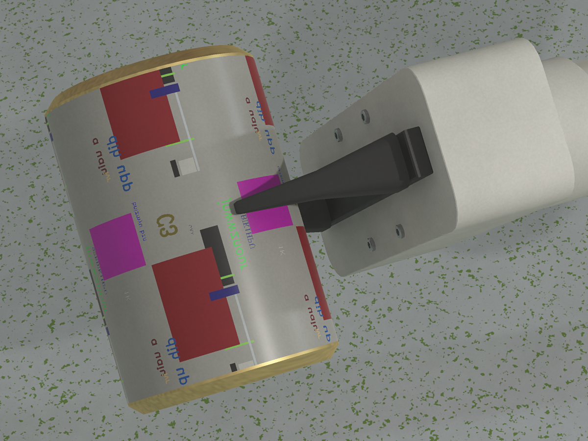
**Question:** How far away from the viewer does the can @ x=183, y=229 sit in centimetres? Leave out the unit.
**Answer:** 62.6

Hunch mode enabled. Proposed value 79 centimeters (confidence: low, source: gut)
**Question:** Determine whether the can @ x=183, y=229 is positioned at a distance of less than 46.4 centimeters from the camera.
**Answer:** no

